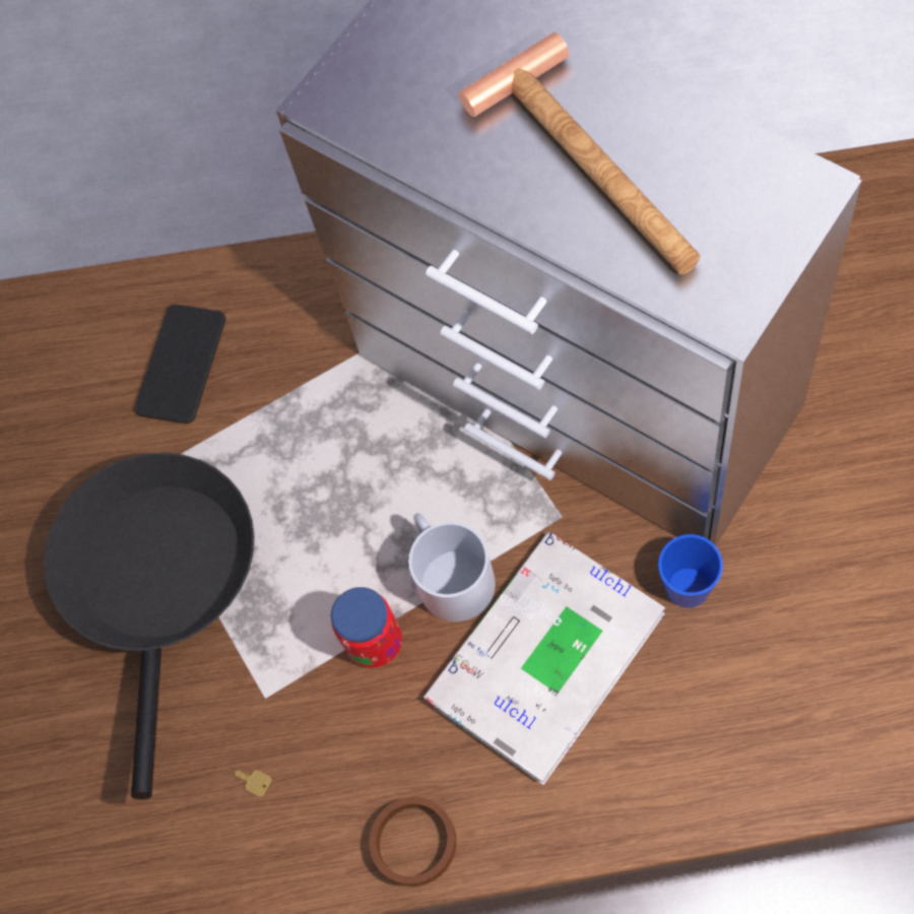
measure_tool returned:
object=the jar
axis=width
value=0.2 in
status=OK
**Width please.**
That 0.2 in doesn't fit this picture. I'd estimate 0.2 ft.

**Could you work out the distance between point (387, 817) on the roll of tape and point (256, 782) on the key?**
0.5 ft

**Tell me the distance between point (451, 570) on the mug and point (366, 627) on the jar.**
0.5 ft

